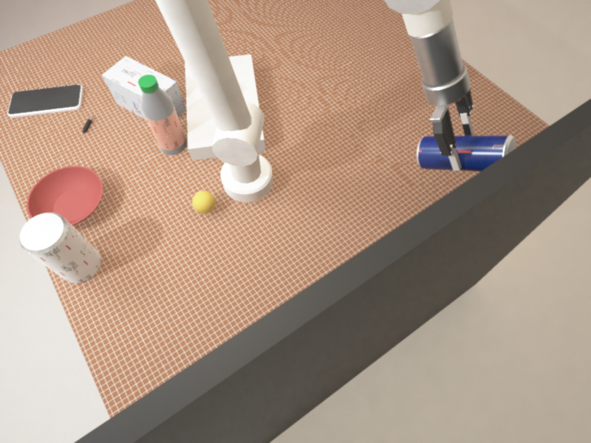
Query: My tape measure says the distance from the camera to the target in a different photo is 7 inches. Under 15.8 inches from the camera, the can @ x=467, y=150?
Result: No.
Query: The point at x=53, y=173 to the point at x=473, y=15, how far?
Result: Approx. 81.5 inches.
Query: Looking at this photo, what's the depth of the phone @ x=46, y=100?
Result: Approx. 33.7 inches.
